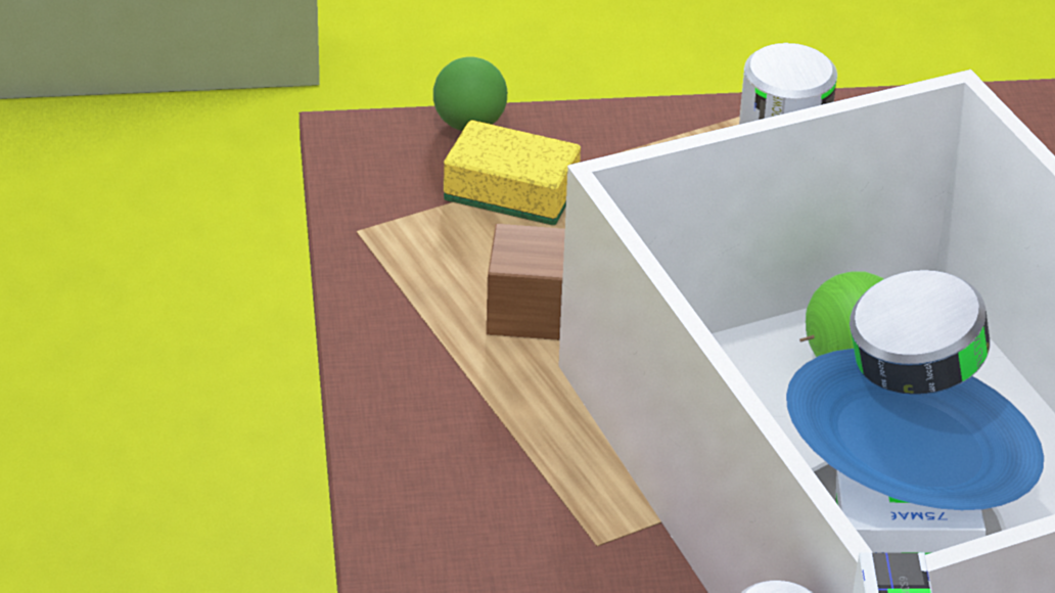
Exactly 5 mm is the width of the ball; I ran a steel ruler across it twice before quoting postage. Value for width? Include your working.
5 mm can't be right, so I'll go by the picture.
Distance ≈ 194.0 cm
Endpoints: (434, 100), (505, 84)
Span in pixels = √((505 − 434)² + (100 − 84)²) = 73 px
Focal length ≈ 2590 px
True span = distance × span in pixels ÷ focal length = 194.0 × 73 ÷ 2590 = 5.5 cm
